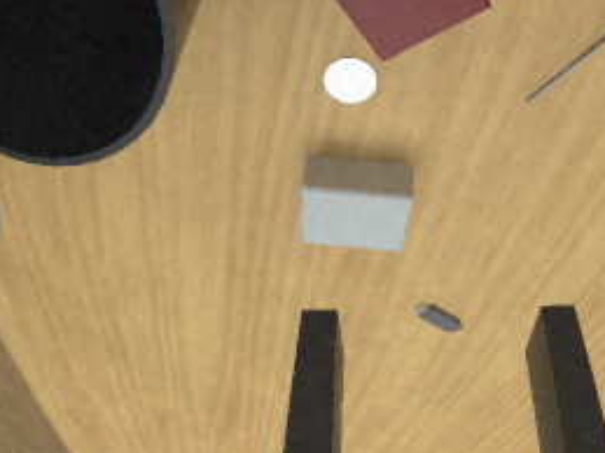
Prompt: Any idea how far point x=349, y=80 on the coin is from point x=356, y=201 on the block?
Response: Around 58 mm

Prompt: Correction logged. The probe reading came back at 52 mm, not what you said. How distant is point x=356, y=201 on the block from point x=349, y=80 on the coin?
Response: 52 mm

